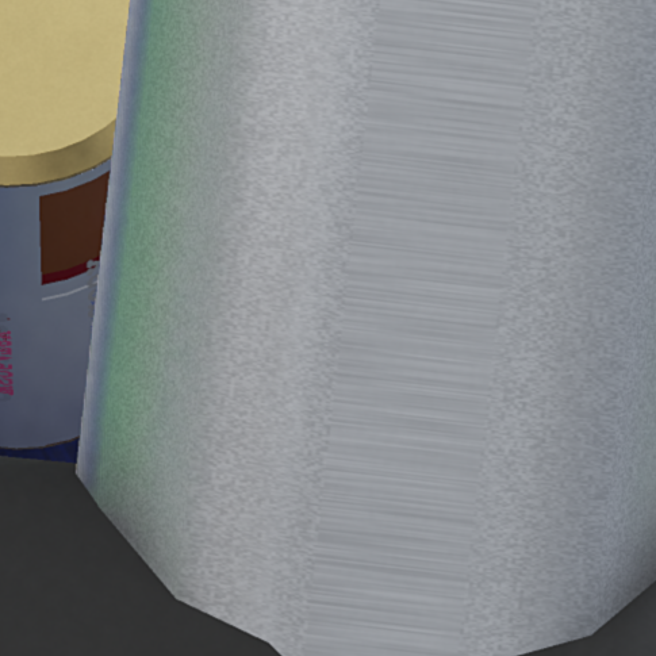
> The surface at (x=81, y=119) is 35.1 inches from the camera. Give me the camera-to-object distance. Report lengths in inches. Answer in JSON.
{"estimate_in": 35.1}
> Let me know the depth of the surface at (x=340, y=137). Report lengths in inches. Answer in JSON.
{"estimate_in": 14.9}
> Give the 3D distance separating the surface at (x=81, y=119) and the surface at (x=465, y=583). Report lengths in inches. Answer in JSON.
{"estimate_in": 20.4}
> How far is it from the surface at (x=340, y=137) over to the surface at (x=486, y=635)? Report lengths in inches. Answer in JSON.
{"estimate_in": 1.7}
